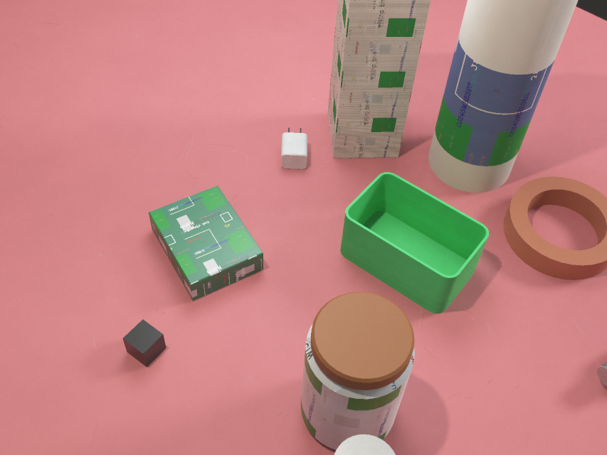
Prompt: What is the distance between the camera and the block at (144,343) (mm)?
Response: About 589 millimetres

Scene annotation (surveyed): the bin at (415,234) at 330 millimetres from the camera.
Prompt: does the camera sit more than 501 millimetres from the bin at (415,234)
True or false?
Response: False

